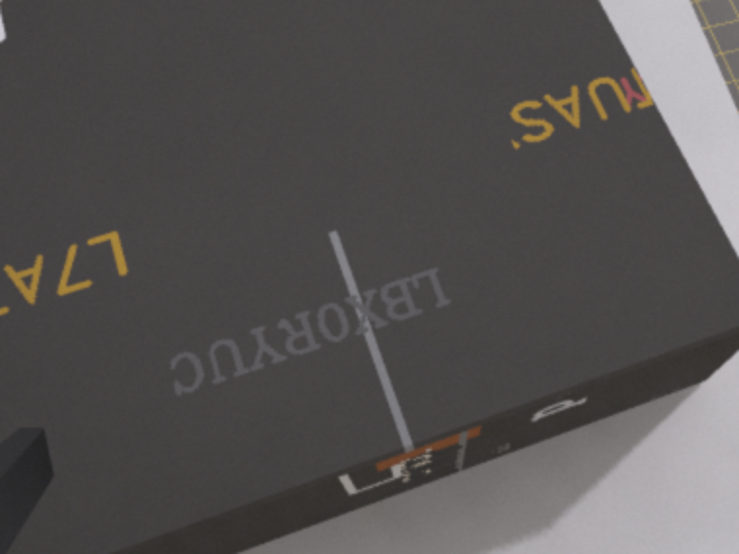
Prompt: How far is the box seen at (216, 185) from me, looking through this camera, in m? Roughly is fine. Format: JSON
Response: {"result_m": 0.15}

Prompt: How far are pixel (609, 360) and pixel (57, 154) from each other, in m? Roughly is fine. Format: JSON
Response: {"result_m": 0.1}

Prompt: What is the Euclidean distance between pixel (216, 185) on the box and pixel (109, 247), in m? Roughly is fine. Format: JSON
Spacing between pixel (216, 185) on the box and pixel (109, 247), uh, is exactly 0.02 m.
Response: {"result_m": 0.02}

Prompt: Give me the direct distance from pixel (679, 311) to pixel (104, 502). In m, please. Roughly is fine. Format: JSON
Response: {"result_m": 0.09}

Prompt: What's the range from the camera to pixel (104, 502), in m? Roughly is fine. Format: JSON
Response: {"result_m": 0.13}

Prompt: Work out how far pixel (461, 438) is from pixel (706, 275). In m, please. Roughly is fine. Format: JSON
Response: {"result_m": 0.05}

